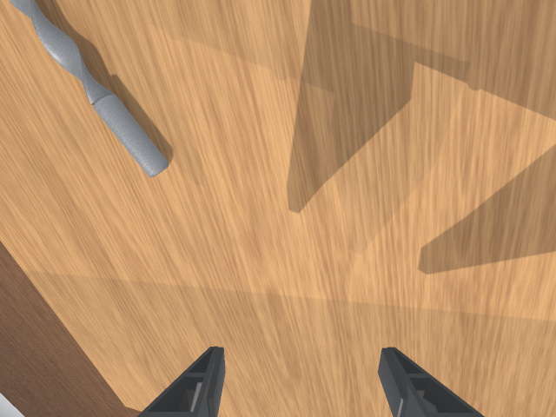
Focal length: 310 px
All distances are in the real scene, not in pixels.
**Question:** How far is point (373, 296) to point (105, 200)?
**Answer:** 15.9 cm

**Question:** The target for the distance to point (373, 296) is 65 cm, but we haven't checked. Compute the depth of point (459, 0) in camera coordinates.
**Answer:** 8.5 cm

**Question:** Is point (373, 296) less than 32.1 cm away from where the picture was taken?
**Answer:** Yes

